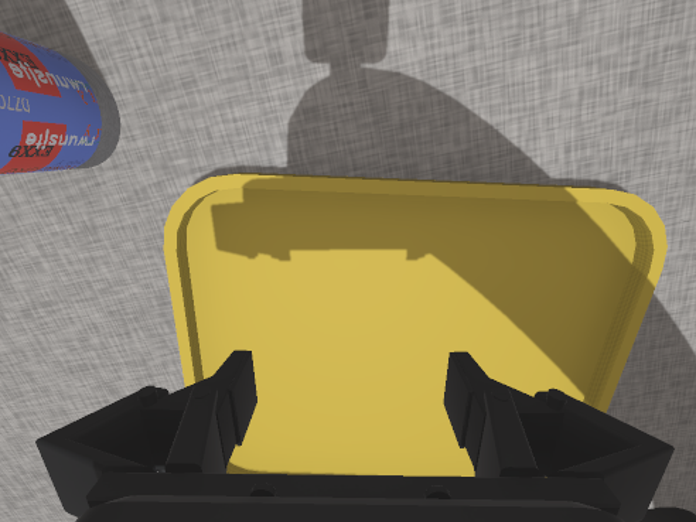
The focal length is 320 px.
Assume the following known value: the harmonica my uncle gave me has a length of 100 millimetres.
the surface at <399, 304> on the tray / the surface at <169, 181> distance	161 millimetres
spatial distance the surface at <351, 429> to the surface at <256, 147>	213 millimetres
